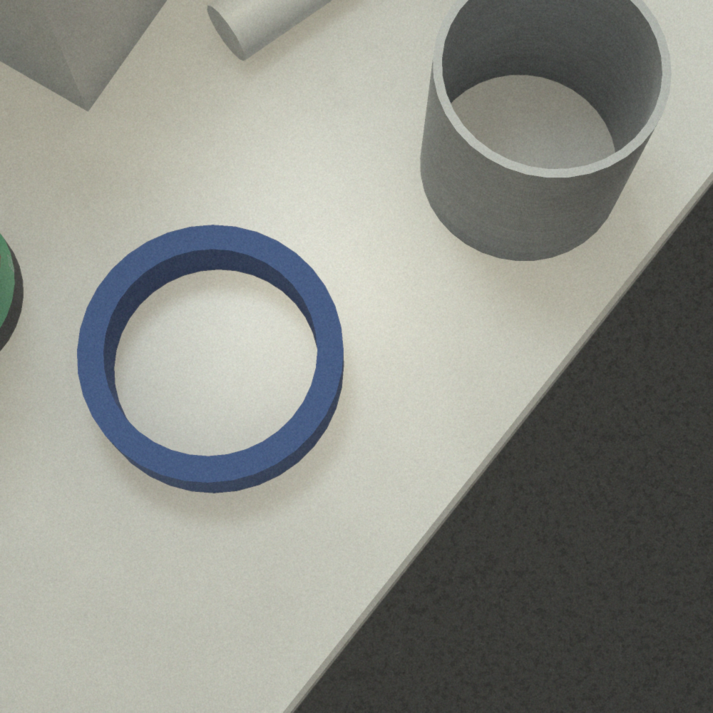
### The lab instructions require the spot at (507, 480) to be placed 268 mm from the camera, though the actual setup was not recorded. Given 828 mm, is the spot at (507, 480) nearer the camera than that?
no

